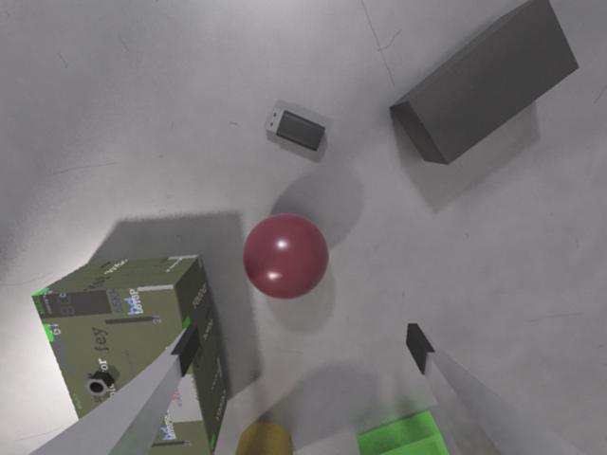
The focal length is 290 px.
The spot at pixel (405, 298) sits 237 millimeters from the camera.
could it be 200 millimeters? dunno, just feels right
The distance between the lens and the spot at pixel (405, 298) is 237 millimeters.
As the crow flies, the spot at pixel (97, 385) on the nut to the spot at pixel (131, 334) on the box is 46 millimeters.
